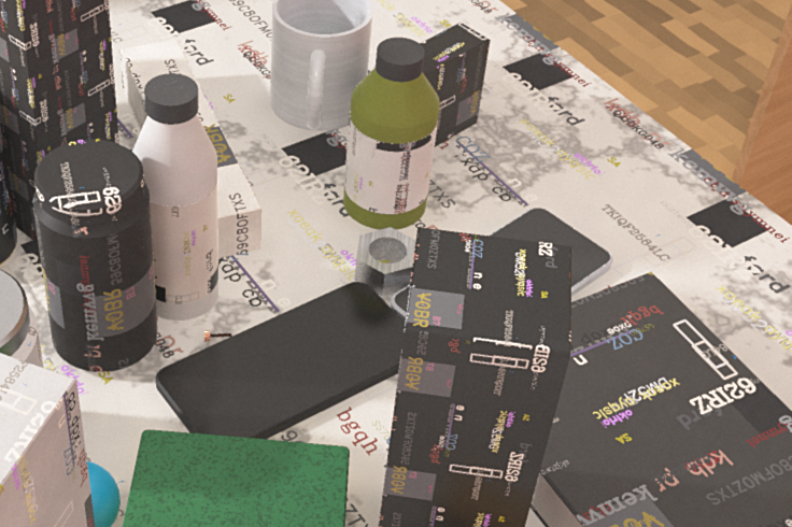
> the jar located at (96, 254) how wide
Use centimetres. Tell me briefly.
Roughly 6.2 cm.
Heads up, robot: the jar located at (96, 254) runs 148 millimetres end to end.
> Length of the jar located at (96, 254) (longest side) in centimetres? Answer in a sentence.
No need to estimate: it's 14.8 cm.
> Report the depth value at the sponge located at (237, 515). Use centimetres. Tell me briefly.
71.1 cm.
